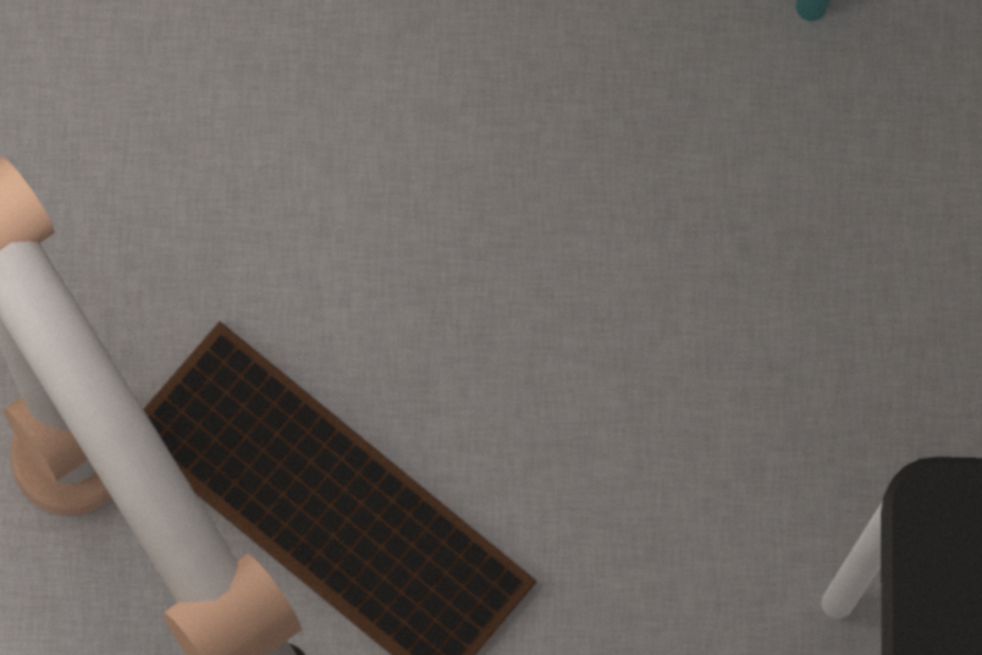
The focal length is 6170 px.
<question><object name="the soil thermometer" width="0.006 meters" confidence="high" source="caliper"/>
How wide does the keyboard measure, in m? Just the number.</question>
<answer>0.13</answer>
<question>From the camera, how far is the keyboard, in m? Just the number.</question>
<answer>5.34</answer>
